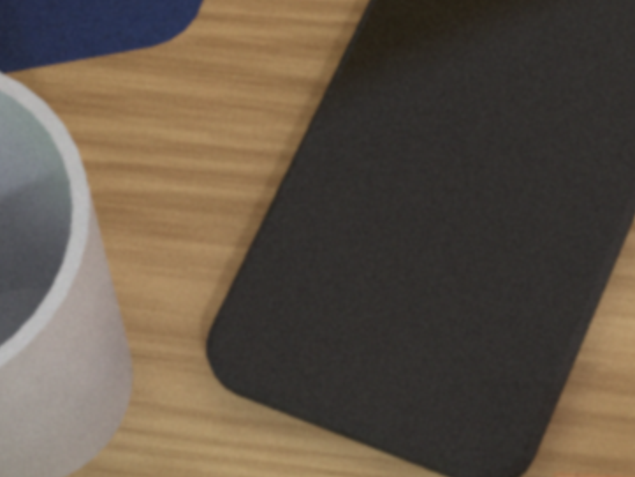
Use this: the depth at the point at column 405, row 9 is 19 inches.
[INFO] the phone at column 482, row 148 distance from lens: 18 inches
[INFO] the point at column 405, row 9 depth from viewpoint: 19 inches
